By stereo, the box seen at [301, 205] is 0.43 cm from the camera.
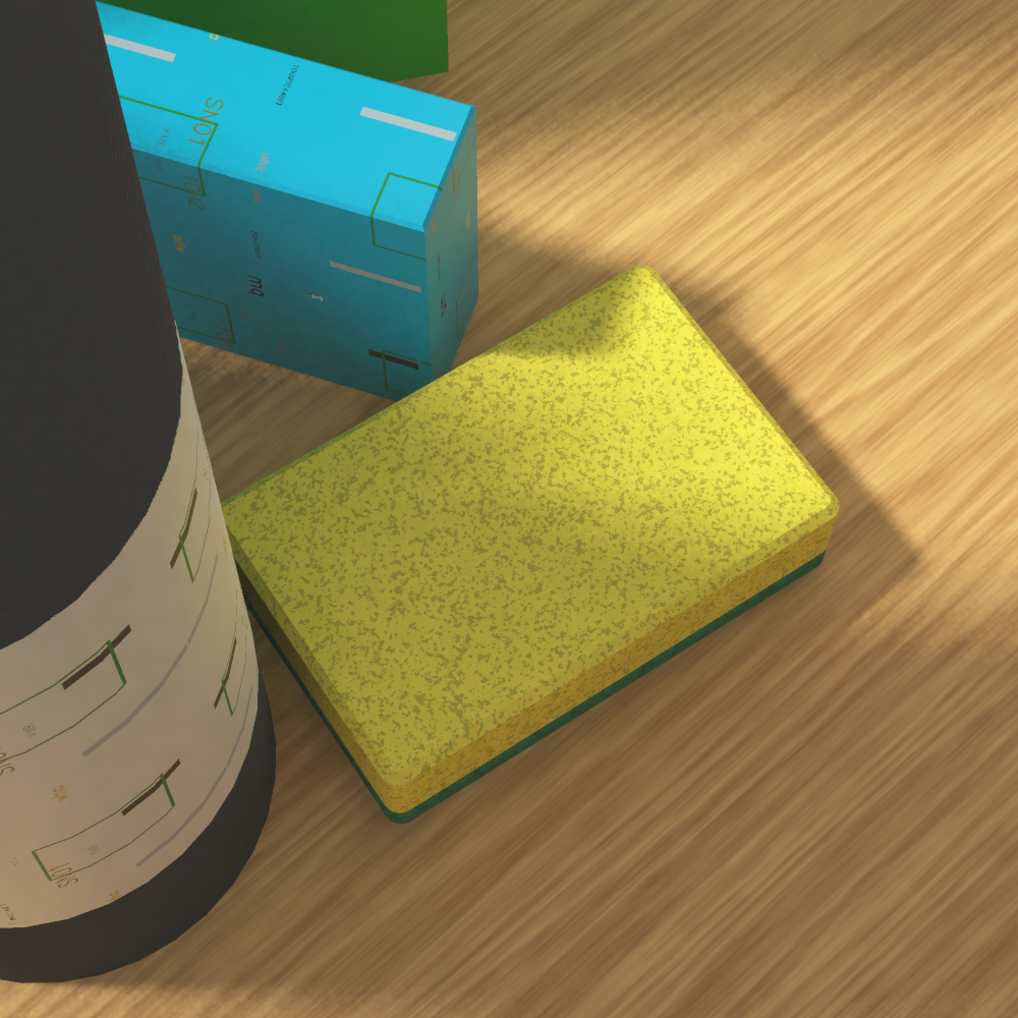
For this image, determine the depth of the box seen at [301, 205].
That 0.43 cm doesn't fit this picture. I'd estimate 0.432 m.
